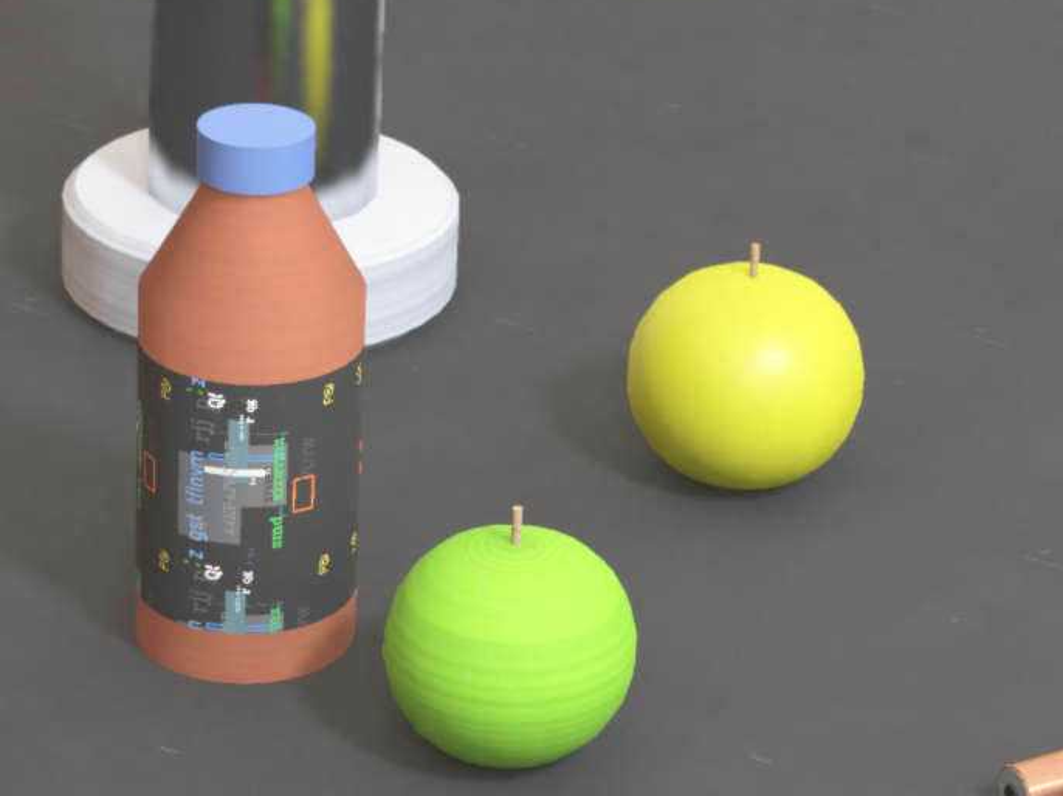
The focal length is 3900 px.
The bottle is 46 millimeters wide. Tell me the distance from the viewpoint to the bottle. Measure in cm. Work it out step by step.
Actual span ≈ 4.6 cm (your figure)
Opposite edges: (136, 391), (361, 395)
Span in pixels = √((361 - 136)² + (395 - 391)²) = 225 px
Depth = focal length × actual span / span in pixels = 3900 × 4.6 / 225 = 79.7 cm
